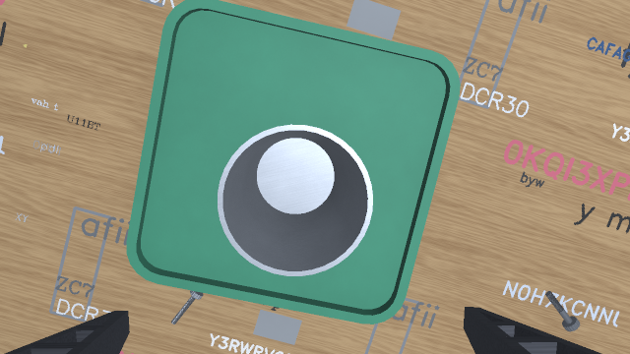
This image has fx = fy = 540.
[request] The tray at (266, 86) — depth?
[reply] Roughly 37.5 cm
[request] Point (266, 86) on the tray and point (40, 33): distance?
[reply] Roughly 15.7 cm
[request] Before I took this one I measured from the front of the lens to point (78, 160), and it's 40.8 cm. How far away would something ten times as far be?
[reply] 408 cm
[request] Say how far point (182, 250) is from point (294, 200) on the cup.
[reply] Roughly 9.7 cm
